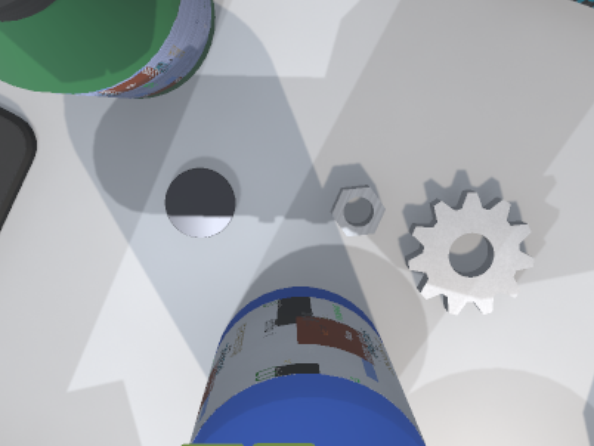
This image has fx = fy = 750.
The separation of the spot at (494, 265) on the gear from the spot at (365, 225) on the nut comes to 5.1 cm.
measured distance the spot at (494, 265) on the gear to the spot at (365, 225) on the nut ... 5.1 cm
